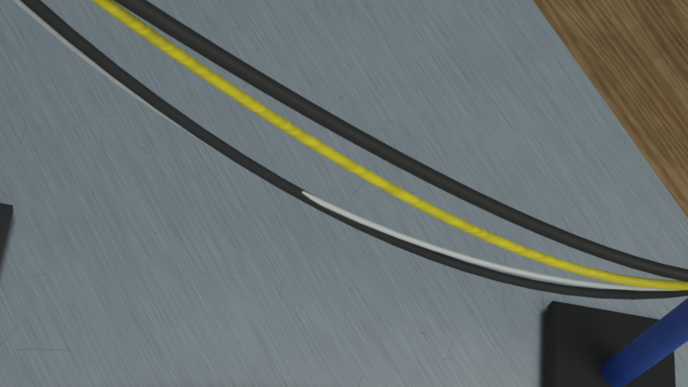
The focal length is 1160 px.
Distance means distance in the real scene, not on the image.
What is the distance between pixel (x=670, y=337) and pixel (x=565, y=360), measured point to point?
approximately 104 millimeters
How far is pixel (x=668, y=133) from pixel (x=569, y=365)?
approximately 1330 millimeters
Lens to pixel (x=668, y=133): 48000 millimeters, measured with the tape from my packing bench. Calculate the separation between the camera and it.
That 48000 millimeters doesn't fit this picture. I'd estimate 2067 millimeters.
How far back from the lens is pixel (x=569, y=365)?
approximately 824 millimeters
